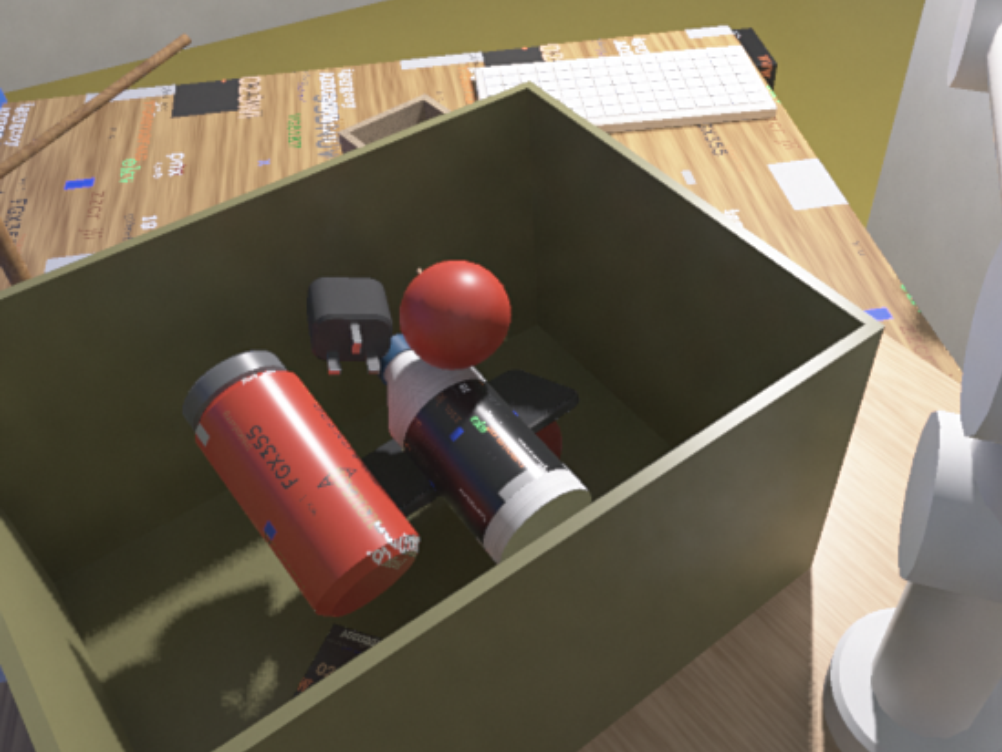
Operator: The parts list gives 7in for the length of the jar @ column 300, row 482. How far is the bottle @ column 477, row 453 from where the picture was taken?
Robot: 25.2in
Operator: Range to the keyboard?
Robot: 49.1in
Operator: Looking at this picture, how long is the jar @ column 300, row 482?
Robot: 7in
